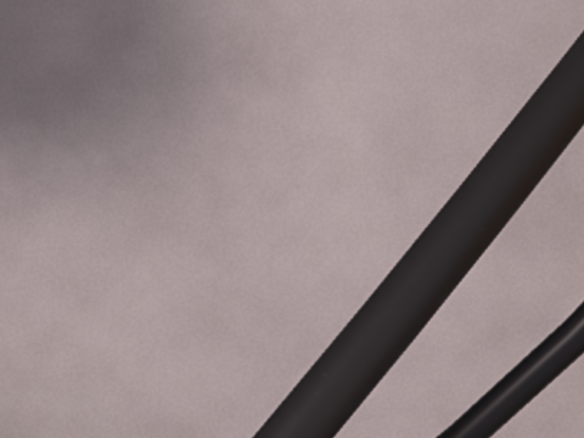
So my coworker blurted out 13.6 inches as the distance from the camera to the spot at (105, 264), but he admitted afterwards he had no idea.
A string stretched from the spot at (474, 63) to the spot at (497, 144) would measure 7.4 inches.
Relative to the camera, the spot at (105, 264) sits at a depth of 18.5 inches.
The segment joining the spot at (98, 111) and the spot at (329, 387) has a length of 8.5 inches.
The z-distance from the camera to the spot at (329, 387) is 10.5 inches.
